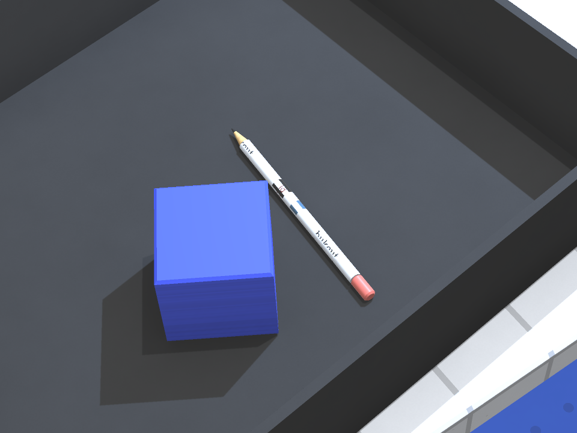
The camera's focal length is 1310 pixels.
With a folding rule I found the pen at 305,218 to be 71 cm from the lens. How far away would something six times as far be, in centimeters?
426 cm
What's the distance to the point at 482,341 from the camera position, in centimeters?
67.4 cm
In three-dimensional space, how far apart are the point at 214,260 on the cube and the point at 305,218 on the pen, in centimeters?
8.9 cm
